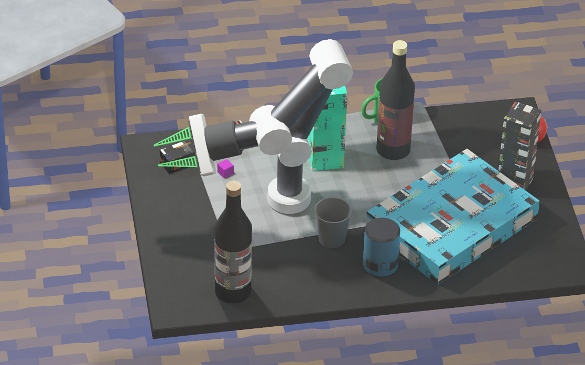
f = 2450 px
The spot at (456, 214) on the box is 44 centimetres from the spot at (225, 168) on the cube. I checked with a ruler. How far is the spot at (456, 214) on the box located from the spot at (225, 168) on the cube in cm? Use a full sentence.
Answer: The spot at (456, 214) on the box and the spot at (225, 168) on the cube are 44 centimetres apart.
